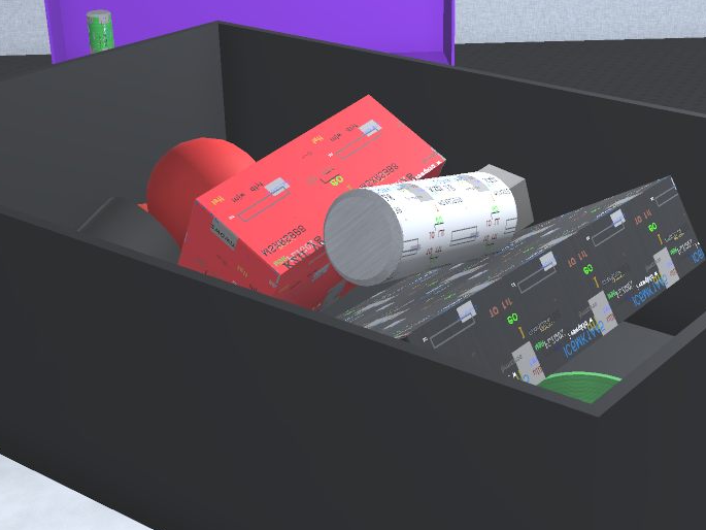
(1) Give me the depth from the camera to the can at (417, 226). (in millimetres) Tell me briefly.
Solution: Somewhere near 705 mm.
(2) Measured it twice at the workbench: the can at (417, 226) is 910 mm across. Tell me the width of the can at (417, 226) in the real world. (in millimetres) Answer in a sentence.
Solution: Roughly 51 mm. The 910 mm figure must have the wrong number or unit.
